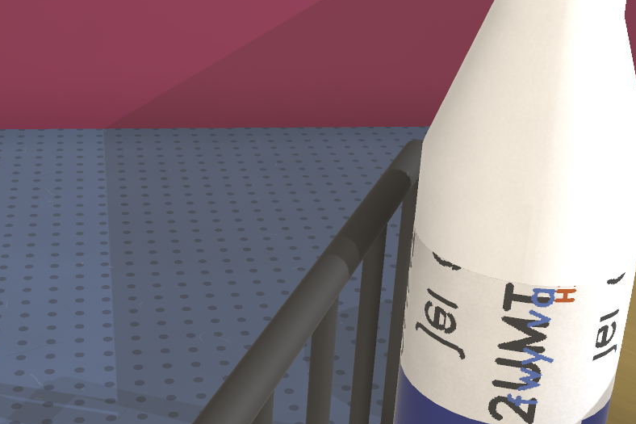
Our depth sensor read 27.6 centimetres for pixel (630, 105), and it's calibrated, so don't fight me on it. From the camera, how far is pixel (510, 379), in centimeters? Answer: It's 29cm away.
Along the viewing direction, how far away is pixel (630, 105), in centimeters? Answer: 27.6cm.
